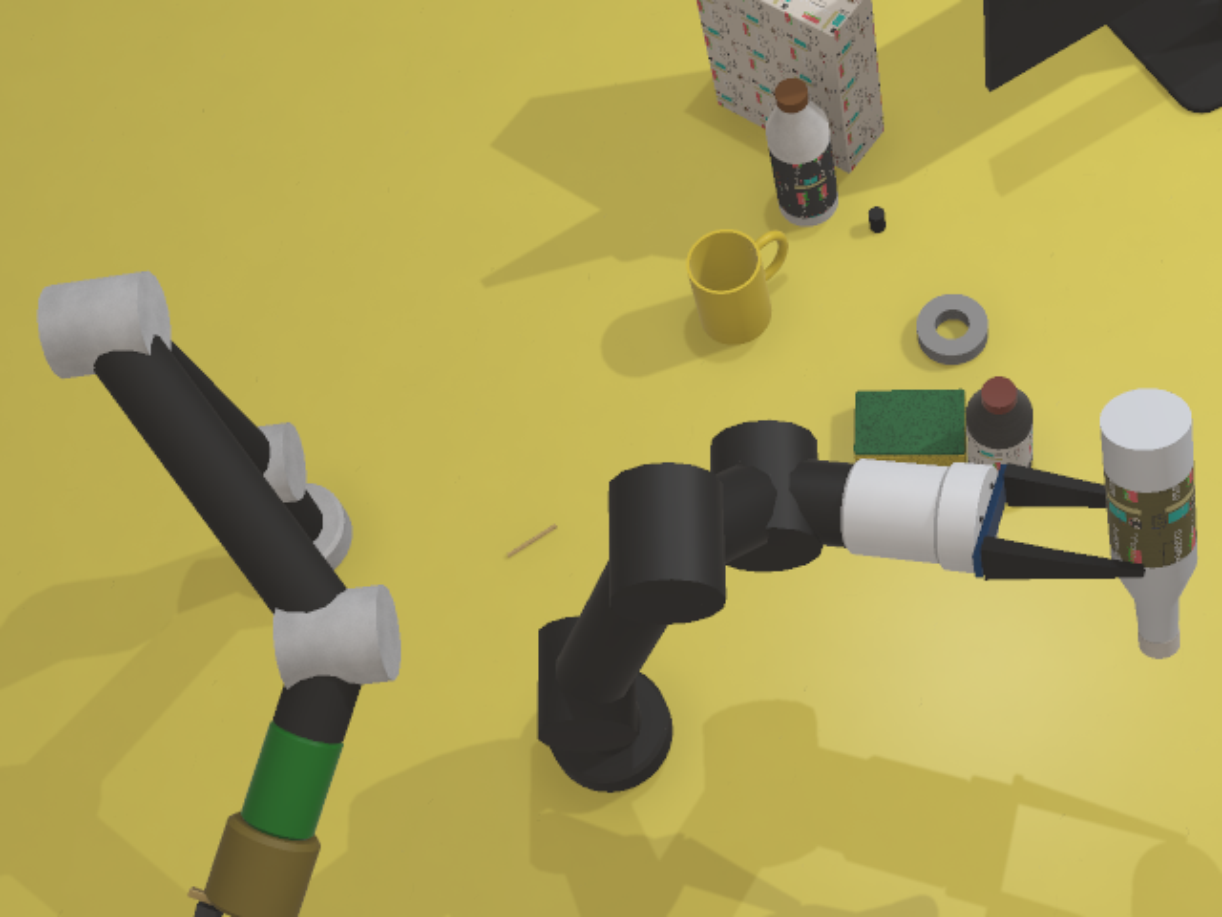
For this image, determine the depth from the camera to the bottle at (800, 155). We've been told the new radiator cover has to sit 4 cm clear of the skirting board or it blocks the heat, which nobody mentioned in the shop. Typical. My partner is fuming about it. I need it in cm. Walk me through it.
Real size ≈ 5.9 cm
Edge pixels: (770, 157), (832, 147)
Size in the image = √((832 − 770)² + (157 − 147)²) = 63 px
Focal length ≈ 2110 px
Depth = focal length × real size ÷ size in the image = 2110 × 5.9 ÷ 63 = 197.6 cm
